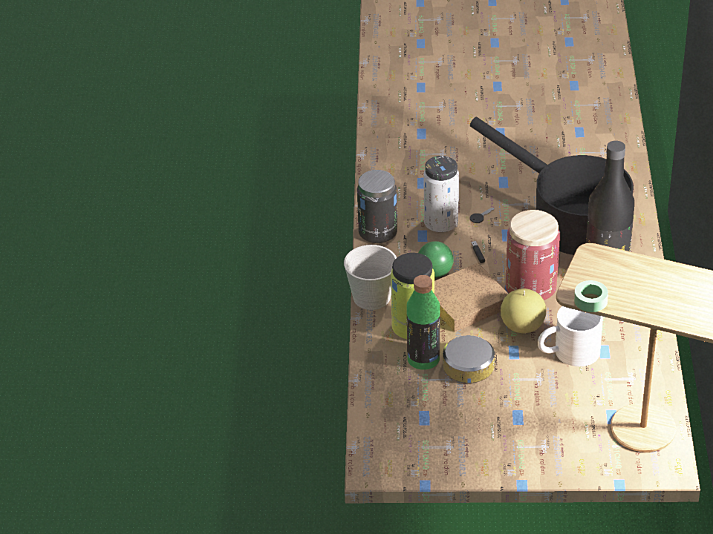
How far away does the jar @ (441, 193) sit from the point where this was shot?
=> approximately 3.29m
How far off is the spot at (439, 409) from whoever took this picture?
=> approximately 3.03m
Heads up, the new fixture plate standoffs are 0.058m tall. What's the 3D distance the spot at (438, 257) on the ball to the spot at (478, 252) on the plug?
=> approximately 0.11m
